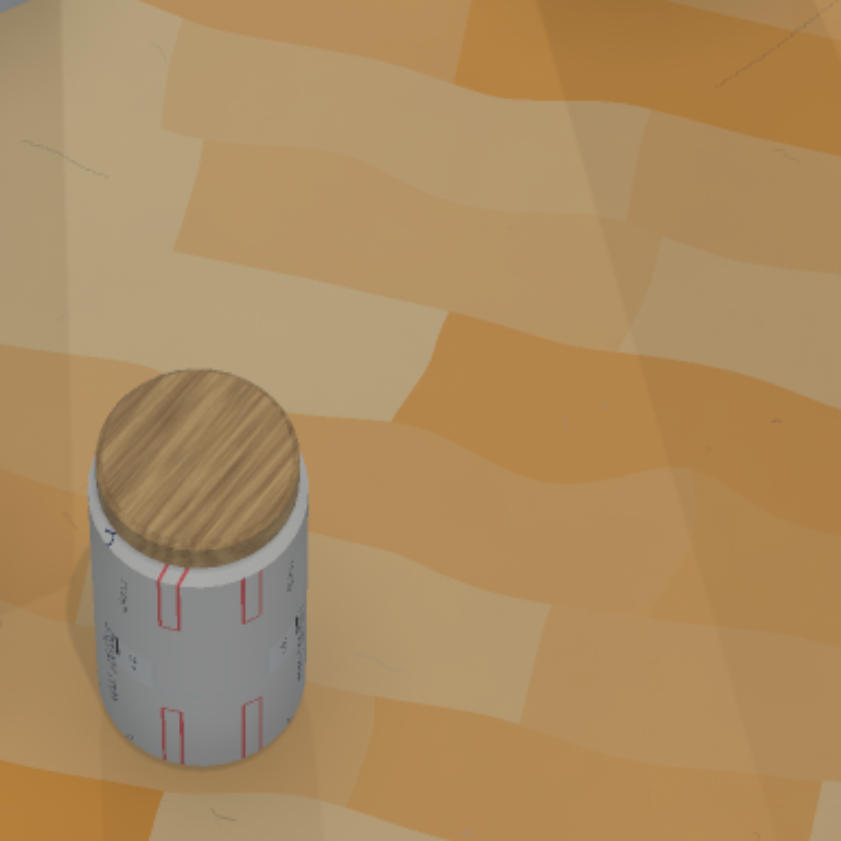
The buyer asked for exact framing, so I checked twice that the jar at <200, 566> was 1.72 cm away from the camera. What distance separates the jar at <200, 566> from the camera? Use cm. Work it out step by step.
1.72 cm can't be right, so I'll go by the picture.
Real size ≈ 6.0 cm
Opposite edges: (93, 567), (305, 567)
Size in pixels = 305 − 93 = 212 px
Focal length ≈ 6090 px
Distance = focal length × real size / size in pixels = 6090 × 6.0 / 212 = 172.4 cm
